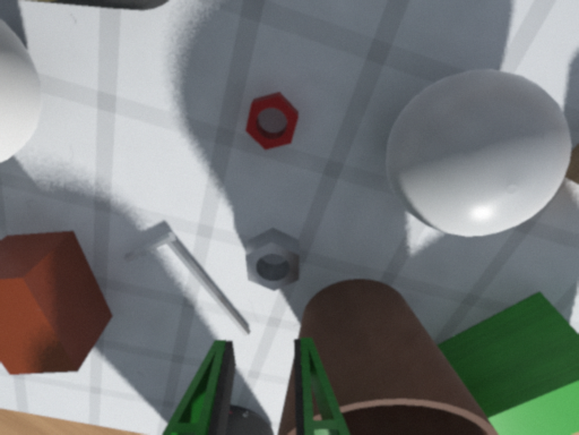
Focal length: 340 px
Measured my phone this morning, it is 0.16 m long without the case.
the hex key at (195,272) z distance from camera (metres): 0.18
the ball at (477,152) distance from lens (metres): 0.1
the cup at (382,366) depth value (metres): 0.13
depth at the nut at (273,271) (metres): 0.18
